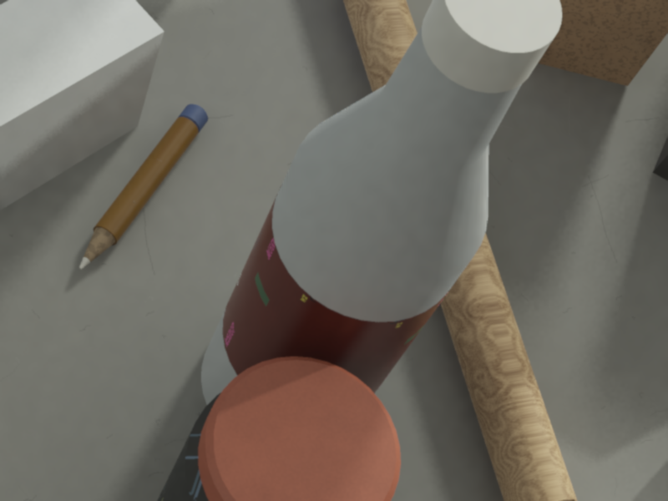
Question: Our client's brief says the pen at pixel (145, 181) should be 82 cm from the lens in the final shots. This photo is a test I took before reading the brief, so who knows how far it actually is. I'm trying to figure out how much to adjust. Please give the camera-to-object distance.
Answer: 57 cm

